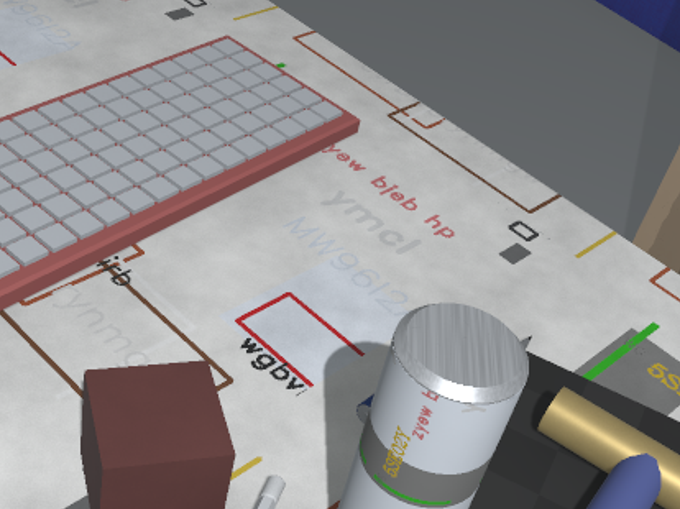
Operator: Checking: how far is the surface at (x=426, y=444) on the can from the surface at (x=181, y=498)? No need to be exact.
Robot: That's roughly 12 centimeters.
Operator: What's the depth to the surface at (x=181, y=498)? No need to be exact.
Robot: Roughly 45 centimeters from the viewpoint.
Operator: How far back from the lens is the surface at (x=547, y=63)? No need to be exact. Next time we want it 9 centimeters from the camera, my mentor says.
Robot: The surface at (x=547, y=63) sits about 272 centimeters away.
